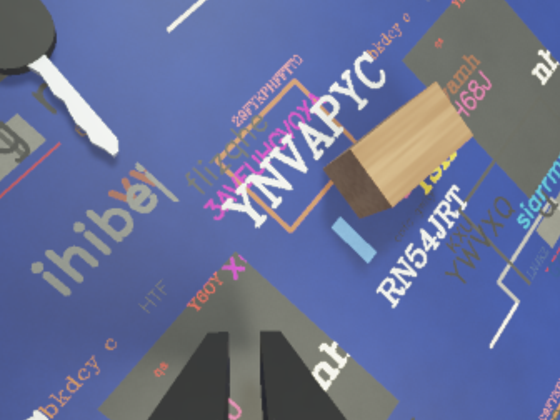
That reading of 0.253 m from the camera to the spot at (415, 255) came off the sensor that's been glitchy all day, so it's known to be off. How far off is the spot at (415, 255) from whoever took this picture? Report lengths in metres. Roughly 0.149 m.
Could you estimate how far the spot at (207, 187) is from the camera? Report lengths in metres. Roughly 0.128 m.
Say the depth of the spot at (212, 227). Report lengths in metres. Approximately 0.126 m.
